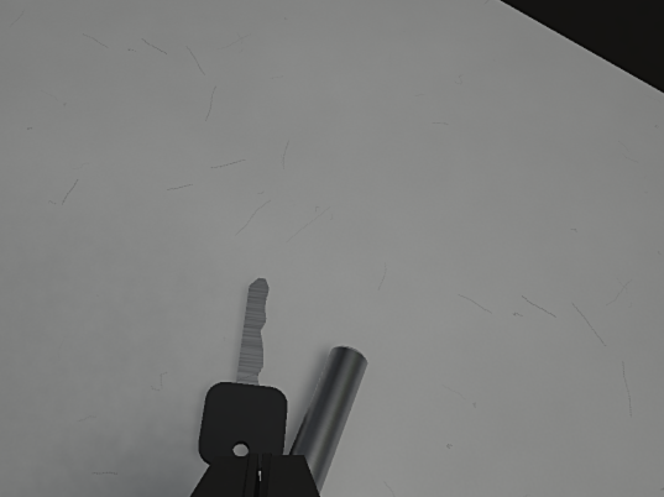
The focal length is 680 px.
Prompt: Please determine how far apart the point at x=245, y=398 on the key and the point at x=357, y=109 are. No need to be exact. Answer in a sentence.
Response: The straight-line distance between the point at x=245, y=398 on the key and the point at x=357, y=109 is 12 cm.

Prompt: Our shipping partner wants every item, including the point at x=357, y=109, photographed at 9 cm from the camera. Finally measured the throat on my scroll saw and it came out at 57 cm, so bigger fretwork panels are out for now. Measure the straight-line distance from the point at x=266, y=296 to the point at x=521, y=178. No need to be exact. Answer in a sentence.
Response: Going straight from the point at x=266, y=296 to the point at x=521, y=178 covers 10 cm.

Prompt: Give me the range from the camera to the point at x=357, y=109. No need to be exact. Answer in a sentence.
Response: The distance between the lens and the point at x=357, y=109 is 24 cm.

